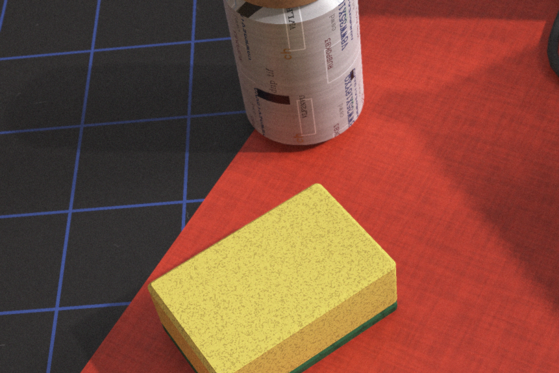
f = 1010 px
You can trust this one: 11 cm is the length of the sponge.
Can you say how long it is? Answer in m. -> 0.11
